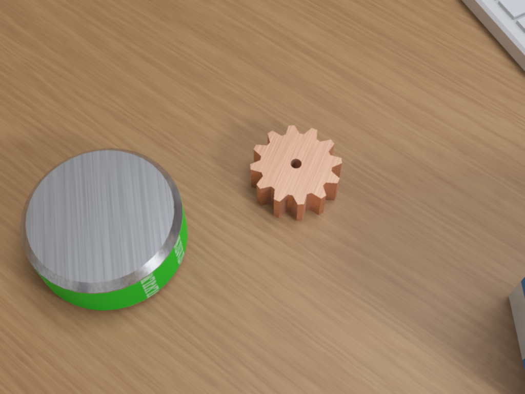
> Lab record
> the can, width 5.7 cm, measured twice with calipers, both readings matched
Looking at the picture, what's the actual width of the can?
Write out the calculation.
Real size = 5.7 cm (your figure)
No estimate is needed, so the answer is 5.7 cm.
